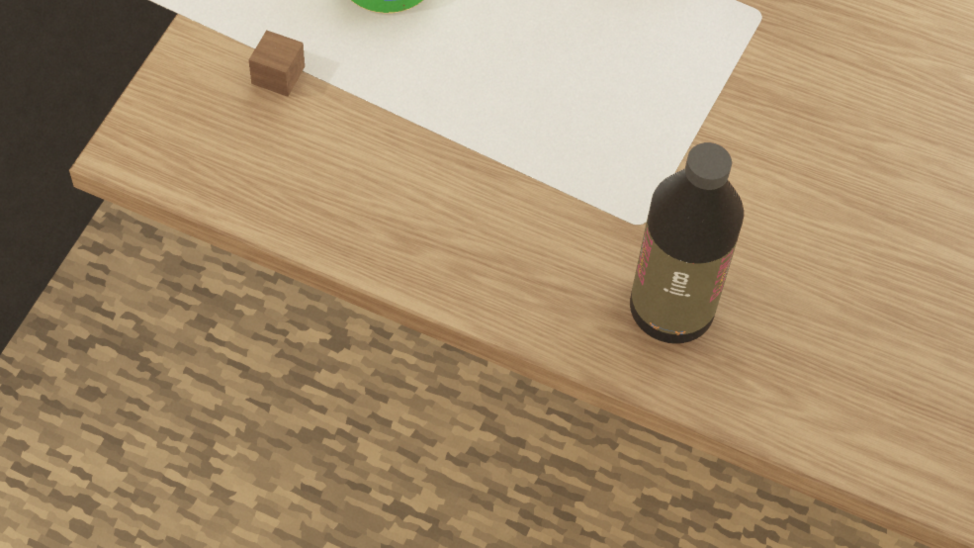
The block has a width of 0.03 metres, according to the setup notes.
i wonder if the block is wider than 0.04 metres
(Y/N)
N

